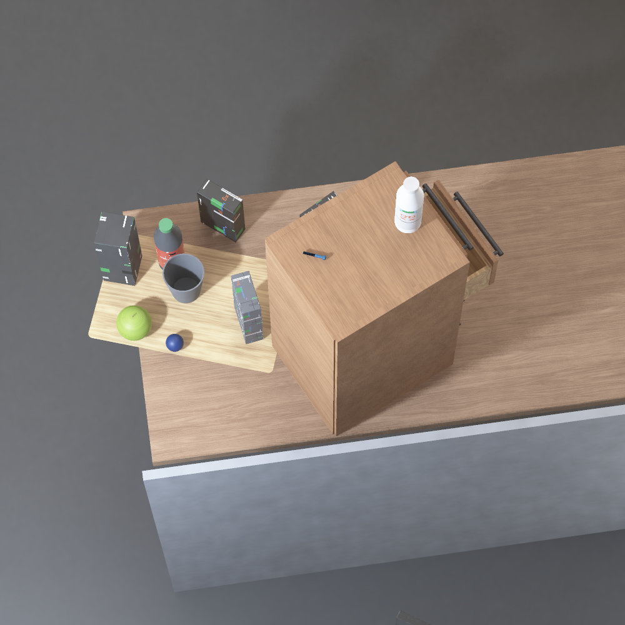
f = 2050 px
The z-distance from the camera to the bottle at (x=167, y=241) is 4.43 m.
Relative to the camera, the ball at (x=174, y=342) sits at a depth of 4.47 m.
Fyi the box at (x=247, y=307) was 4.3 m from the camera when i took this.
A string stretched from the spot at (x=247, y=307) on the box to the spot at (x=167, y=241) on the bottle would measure 0.24 m.
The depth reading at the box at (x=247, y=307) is 4.3 m.
